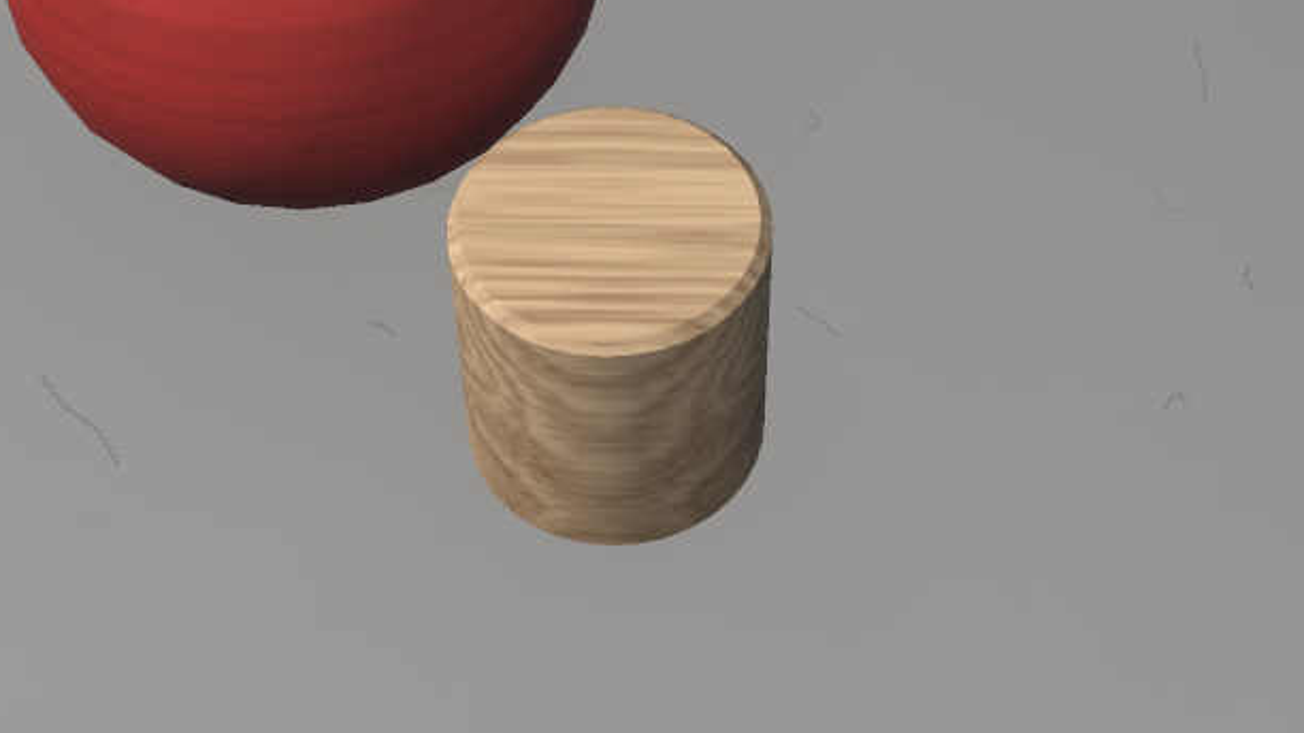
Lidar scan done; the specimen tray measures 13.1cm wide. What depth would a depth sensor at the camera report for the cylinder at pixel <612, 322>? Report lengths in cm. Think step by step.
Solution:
Actual size ≈ 3.1 cm
Opposite edges: (457, 326), (768, 326)
Size in the image = 768 − 457 = 311 px
Focal length ≈ 2400 px
Distance from the camera = focal length × actual size ÷ size in the image = 2400 × 3.1 ÷ 311 = 23.9 cm
